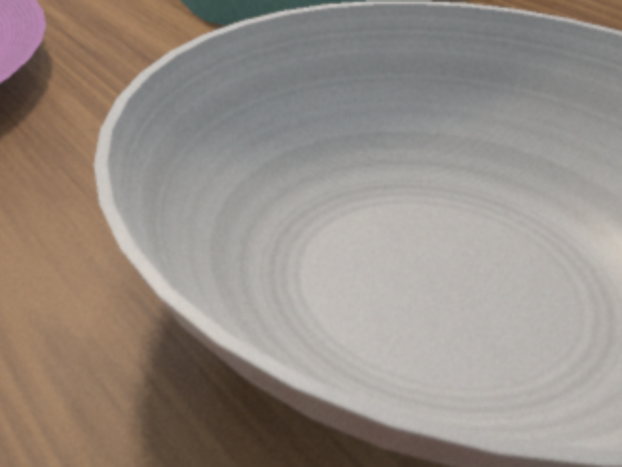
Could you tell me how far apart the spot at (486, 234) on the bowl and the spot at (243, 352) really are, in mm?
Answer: 133mm
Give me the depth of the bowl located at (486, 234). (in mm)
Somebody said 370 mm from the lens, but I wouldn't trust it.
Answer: 231mm
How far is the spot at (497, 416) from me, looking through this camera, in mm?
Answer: 170mm
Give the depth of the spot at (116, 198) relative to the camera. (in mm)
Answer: 154mm
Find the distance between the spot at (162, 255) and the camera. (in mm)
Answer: 166mm
